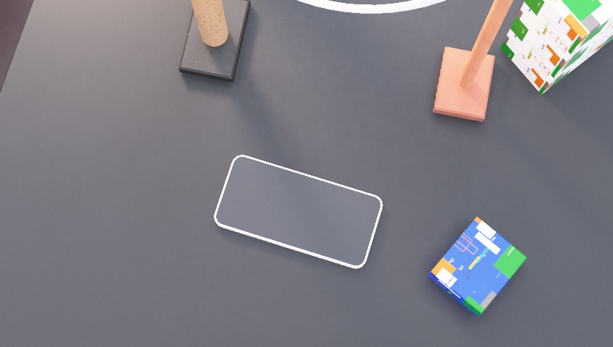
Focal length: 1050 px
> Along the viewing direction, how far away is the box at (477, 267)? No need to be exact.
1.01 m.
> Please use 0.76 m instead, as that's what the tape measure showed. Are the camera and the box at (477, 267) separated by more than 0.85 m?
No.
